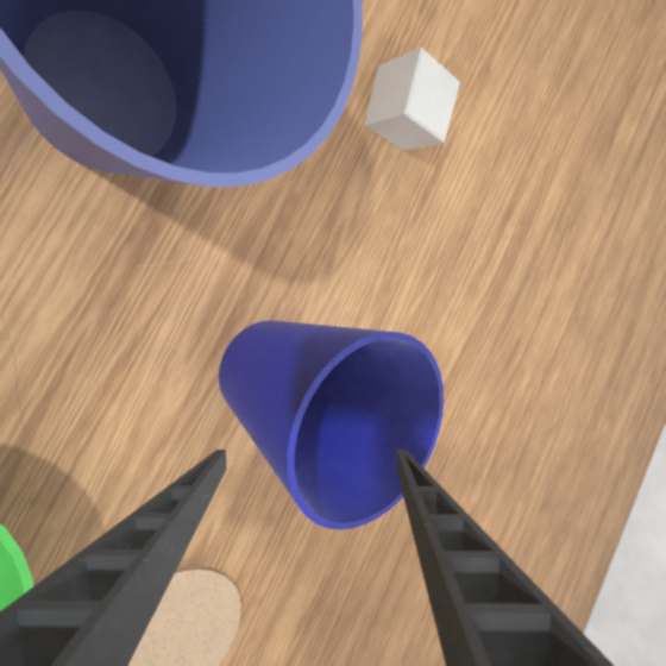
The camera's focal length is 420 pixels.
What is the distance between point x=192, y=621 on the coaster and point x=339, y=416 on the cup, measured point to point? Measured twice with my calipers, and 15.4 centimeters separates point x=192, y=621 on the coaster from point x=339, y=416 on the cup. 15.4 centimeters
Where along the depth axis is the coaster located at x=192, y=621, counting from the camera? 25.2 centimeters
